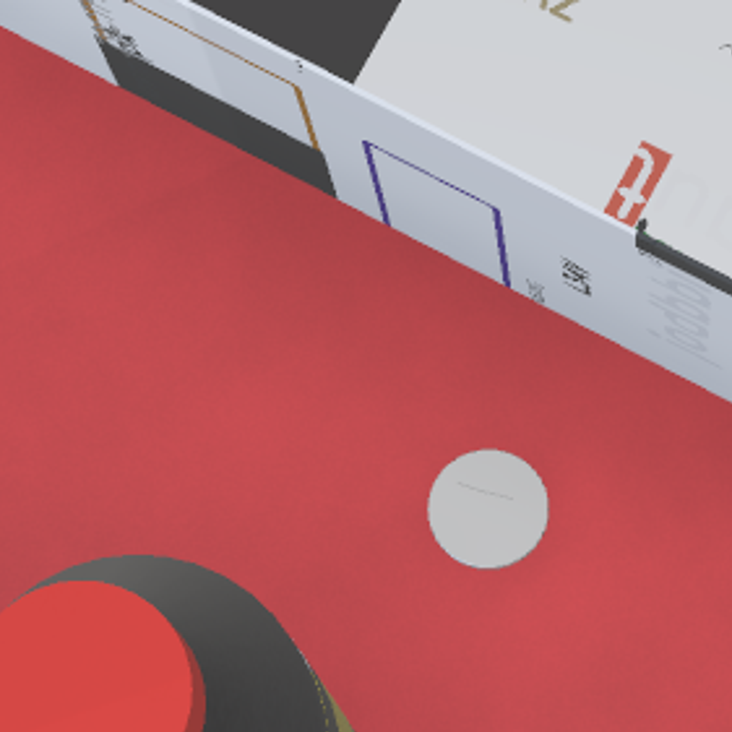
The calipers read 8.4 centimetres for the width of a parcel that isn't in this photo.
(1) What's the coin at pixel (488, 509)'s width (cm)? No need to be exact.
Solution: Around 2 centimetres.
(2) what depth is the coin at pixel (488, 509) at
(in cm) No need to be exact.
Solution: Around 55 centimetres.
